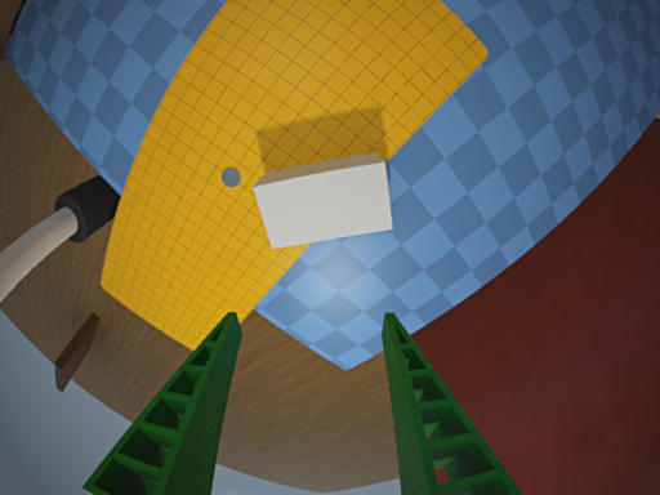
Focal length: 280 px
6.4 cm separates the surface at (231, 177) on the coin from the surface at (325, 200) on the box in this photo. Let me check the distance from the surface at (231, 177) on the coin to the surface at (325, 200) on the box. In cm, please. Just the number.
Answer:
6.4
